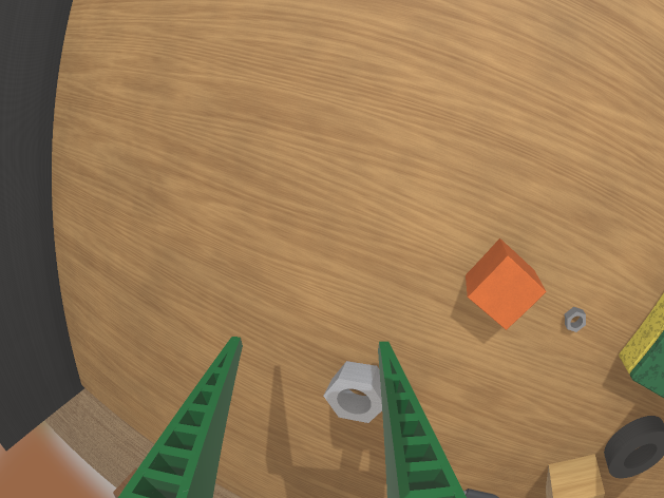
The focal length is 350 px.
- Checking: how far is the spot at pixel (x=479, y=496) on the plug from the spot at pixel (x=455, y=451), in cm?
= 6.9
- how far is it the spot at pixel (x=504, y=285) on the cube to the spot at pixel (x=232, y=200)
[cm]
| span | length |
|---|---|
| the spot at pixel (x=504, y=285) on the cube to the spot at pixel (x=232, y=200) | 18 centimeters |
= 18
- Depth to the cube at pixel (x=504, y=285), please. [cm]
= 16.4
